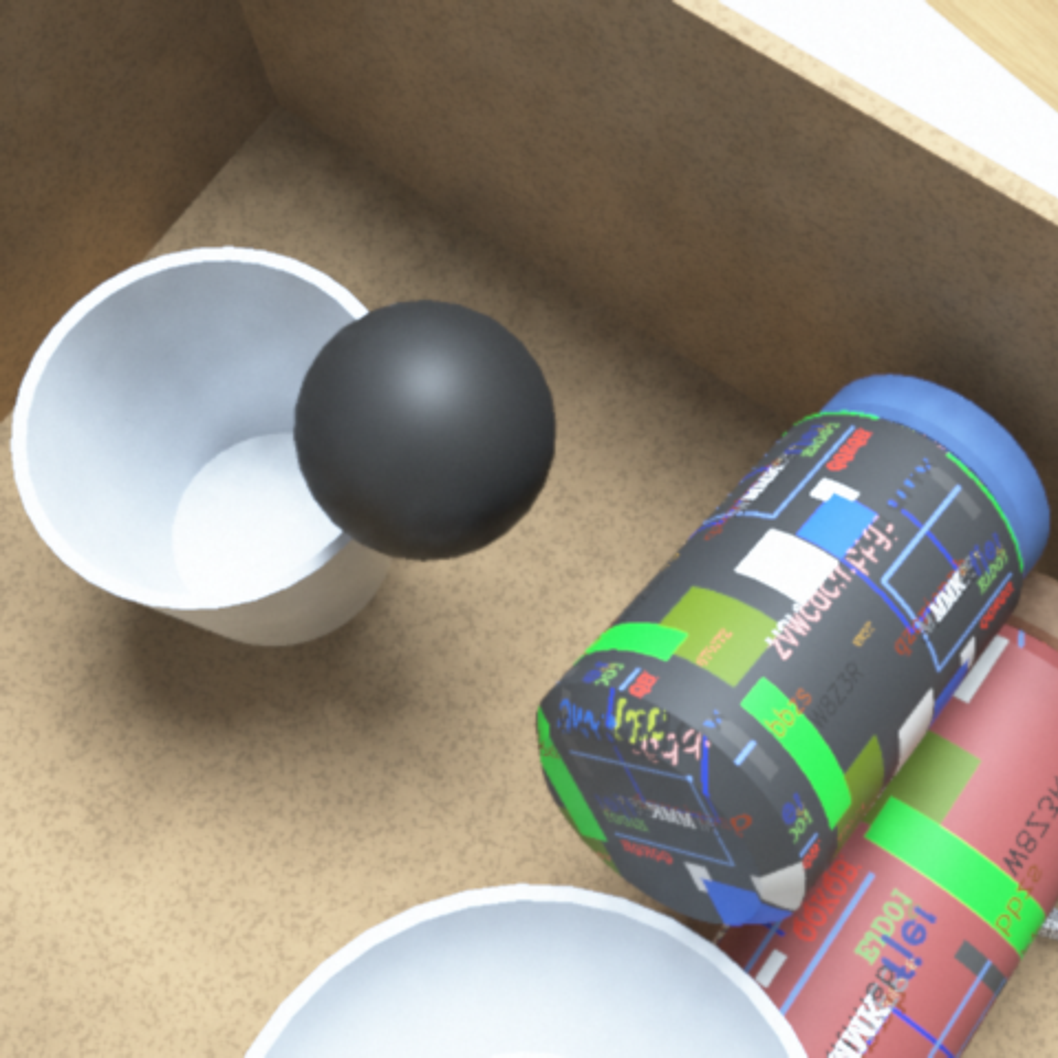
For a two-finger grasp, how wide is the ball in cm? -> Just about 5.5 cm.
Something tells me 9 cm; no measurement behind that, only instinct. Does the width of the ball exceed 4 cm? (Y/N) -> Y
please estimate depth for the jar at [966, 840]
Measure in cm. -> Maybe 40.6 cm.
